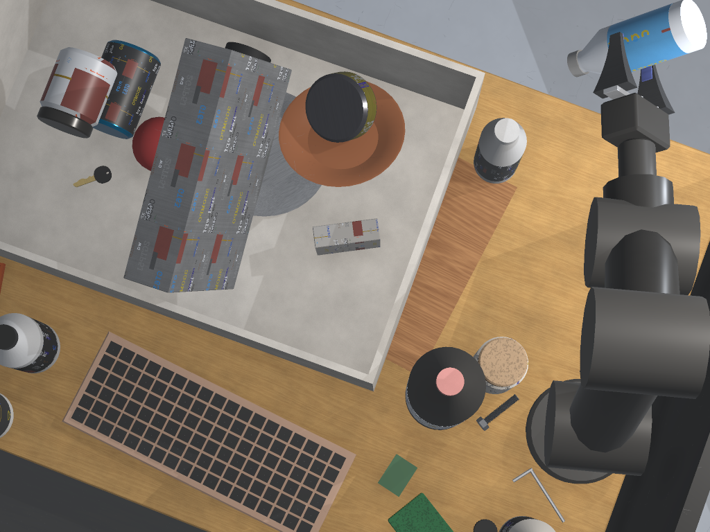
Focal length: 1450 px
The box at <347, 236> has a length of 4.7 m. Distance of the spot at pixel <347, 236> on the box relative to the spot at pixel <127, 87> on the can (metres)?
0.34 m
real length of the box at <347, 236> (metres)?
About 0.08 m, going by the photo. Is 4.7 m a typo?
